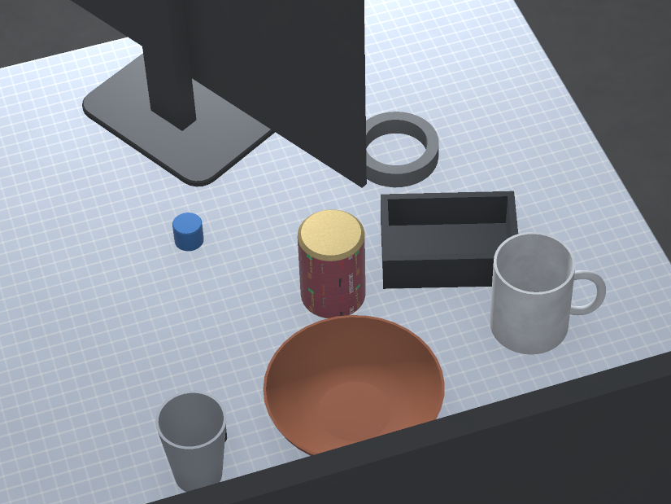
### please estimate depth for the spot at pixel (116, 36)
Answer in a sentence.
The depth is 358 cm.

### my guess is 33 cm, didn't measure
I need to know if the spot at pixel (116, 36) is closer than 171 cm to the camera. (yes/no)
no

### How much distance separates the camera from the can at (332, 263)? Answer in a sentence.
That's 206 cm.

